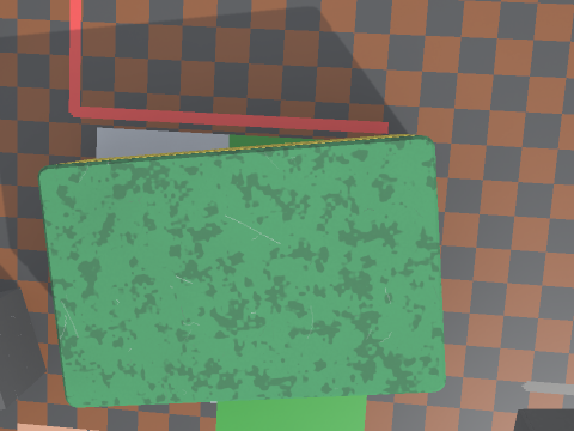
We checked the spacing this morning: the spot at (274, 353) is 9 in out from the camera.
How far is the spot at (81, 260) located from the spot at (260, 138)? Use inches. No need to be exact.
Straight line: 3 in.

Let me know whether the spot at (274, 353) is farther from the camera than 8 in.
yes

